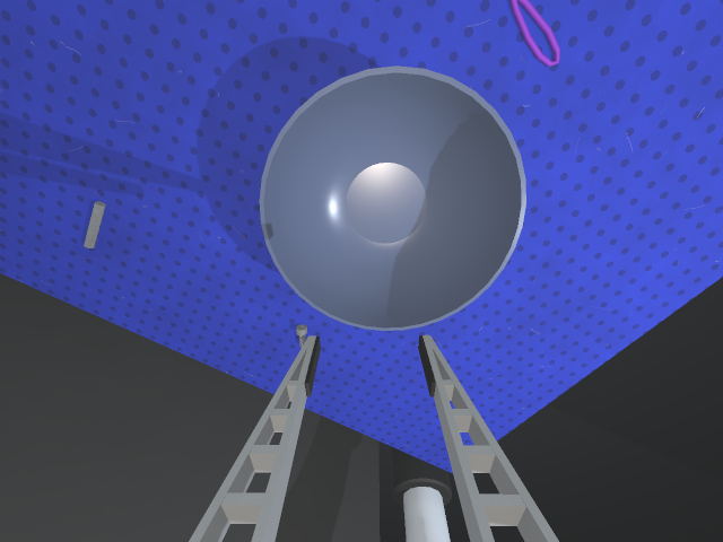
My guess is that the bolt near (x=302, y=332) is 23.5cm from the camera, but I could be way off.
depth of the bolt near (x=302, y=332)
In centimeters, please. 30.1cm
